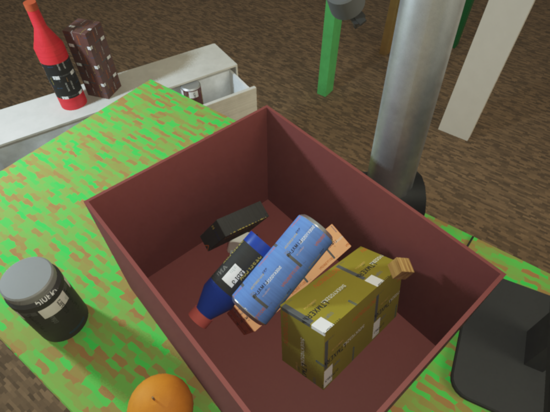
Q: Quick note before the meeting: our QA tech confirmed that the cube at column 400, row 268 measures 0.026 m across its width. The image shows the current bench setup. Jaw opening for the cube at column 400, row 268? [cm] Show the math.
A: True size ≈ 2.6 cm, as given
There's nothing to calculate: the width is 2.6 cm.
